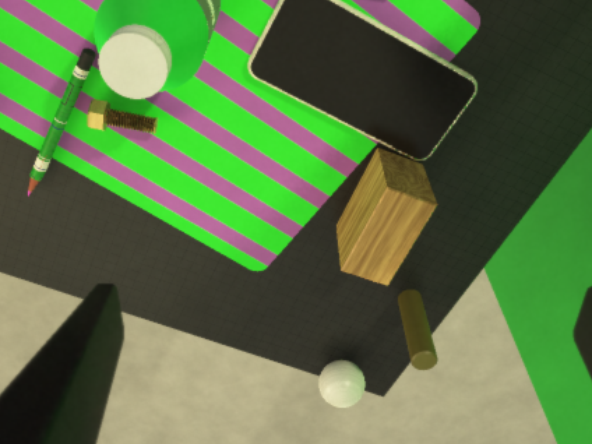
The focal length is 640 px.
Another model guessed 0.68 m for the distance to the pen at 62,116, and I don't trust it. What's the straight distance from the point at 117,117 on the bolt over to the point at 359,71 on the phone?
0.162 m
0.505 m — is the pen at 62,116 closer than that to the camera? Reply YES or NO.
YES
